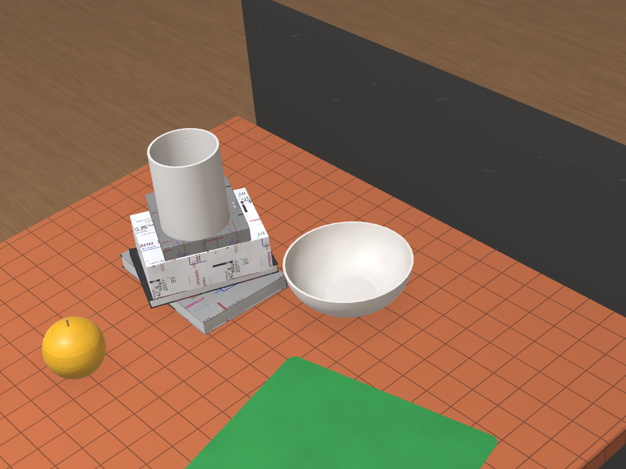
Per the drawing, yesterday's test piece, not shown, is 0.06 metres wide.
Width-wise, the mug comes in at 0.09 metres.
